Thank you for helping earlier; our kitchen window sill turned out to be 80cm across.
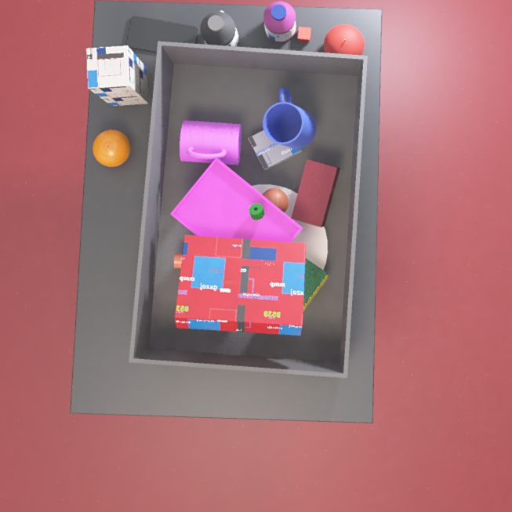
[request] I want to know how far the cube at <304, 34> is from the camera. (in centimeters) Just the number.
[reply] 184
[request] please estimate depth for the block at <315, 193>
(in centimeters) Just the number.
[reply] 176
